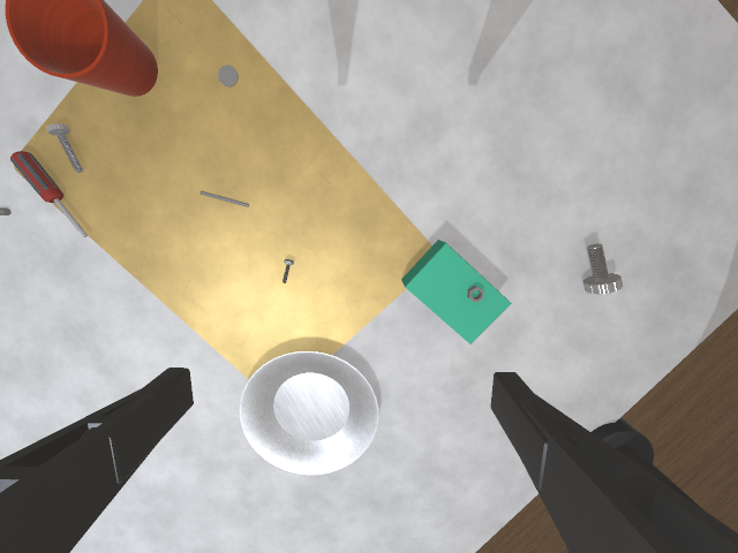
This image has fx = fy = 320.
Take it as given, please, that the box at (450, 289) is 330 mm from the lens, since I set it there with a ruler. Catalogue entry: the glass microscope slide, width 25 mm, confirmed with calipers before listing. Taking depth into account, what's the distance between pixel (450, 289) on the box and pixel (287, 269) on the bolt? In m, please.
Between pixel (450, 289) on the box and pixel (287, 269) on the bolt, the distance is 0.178 metres.
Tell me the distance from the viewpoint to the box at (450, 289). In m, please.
The depth of the box at (450, 289) is 0.33 metres.
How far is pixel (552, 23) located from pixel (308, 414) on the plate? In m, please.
Measured in 3D, the distance from pixel (308, 414) on the plate to pixel (552, 23) is 0.501 metres.
